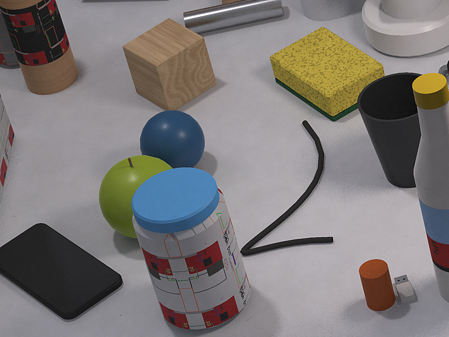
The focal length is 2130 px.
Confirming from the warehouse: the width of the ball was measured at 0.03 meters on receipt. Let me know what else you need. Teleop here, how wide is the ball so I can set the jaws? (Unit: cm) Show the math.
Physical size ~ 3.0 cm (from the question)
So the width is 3.0 cm.
